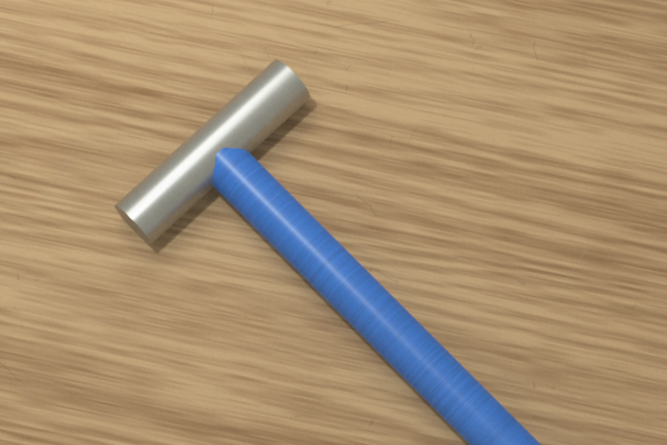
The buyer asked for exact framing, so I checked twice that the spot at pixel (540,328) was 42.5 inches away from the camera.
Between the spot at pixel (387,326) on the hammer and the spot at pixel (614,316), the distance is 4.6 inches.
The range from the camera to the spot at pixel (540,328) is 42.5 inches.
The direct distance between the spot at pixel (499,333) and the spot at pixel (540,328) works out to 0.8 inches.
